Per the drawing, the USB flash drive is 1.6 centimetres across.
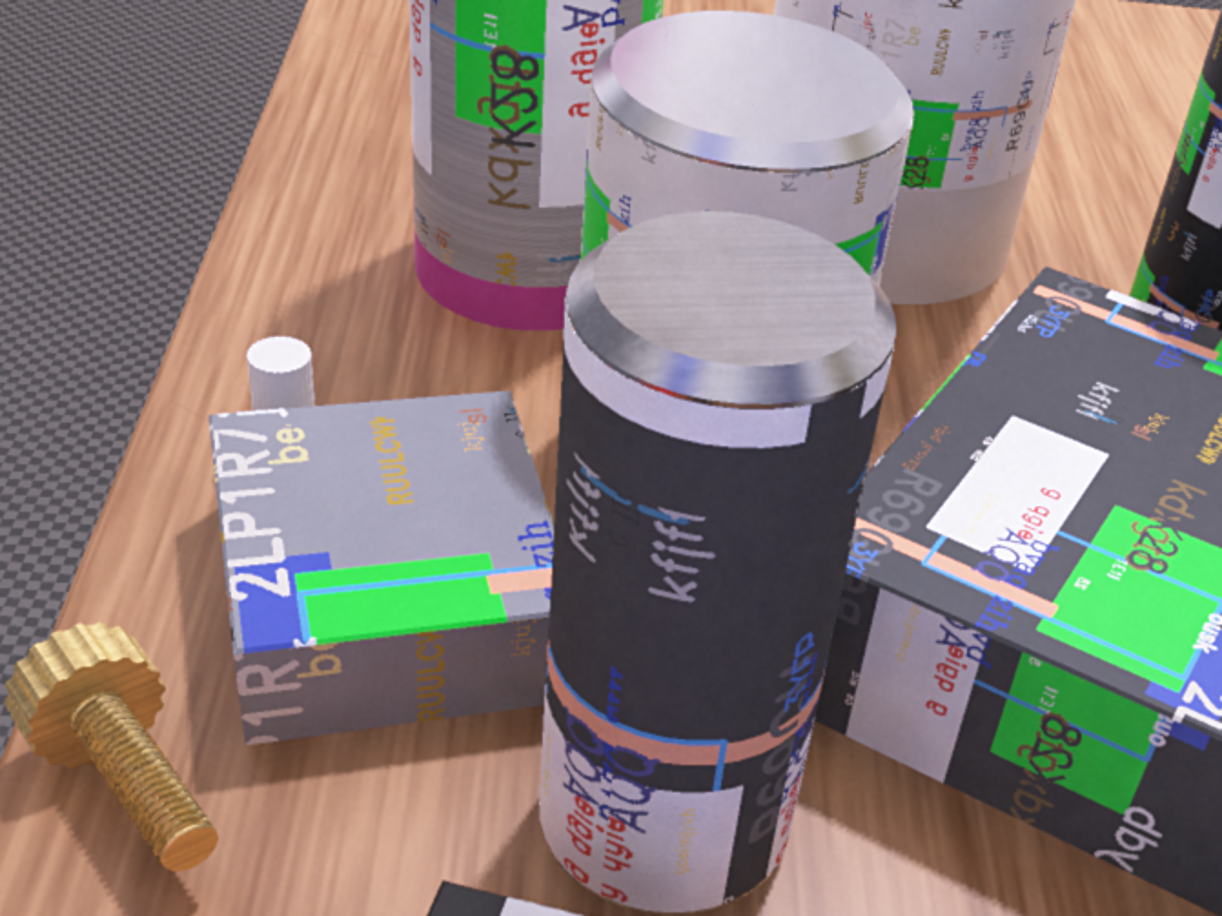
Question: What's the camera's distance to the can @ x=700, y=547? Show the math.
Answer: Actual size ≈ 5.0 cm
Endpoints: (554, 533), (839, 593)
Size in the image = √((839 − 554)² + (593 − 533)²) = 291 px
Focal length ≈ 1640 px
Depth = focal length × actual size / size in the image = 1640 × 5.0 / 291 = 28.2 cm
